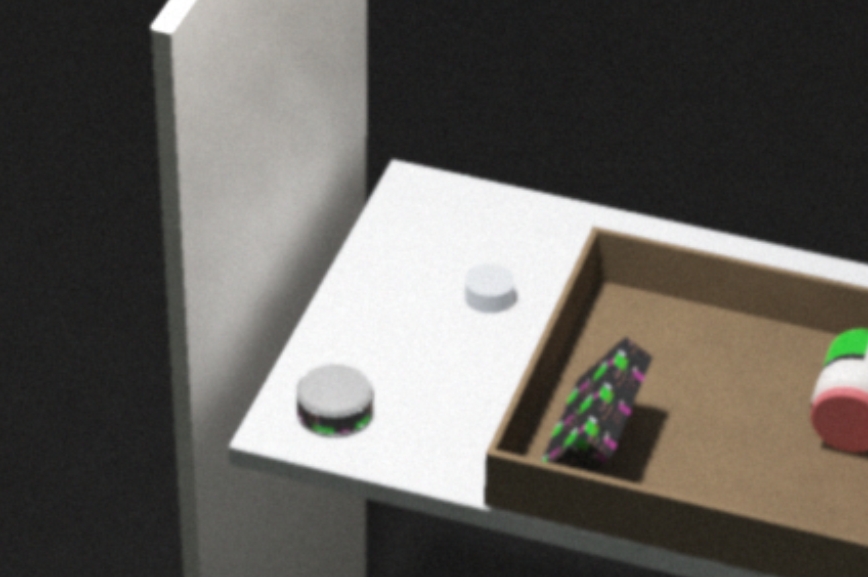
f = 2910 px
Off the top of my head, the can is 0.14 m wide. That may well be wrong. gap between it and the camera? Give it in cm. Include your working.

True span ≈ 8.4 cm
Endpoints: (295, 400), (373, 400)
Apparent span = 373 - 295 = 78 px
Depth = focal length · true span / apparent span = 2910 · 8.4 / 78 = 313.4 cm
